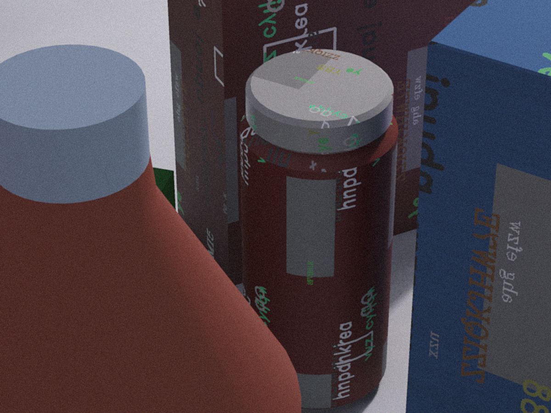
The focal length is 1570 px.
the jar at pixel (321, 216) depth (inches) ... 23.7
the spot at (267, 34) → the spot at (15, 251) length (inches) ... 15.2
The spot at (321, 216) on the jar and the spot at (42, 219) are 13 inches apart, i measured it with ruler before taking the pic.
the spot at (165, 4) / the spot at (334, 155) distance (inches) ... 16
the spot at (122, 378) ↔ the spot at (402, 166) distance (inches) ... 18.7
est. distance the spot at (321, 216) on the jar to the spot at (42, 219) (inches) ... 13
